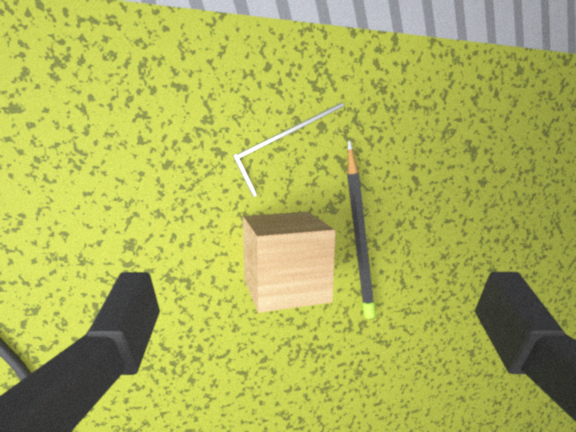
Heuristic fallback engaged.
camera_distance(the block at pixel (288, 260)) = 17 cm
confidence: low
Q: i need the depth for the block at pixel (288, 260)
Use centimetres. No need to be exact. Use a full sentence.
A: The block at pixel (288, 260) sits 19 cm from the camera.
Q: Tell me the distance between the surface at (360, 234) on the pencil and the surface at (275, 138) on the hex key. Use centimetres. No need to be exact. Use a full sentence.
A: The 3D distance between the surface at (360, 234) on the pencil and the surface at (275, 138) on the hex key comes to 8 cm.
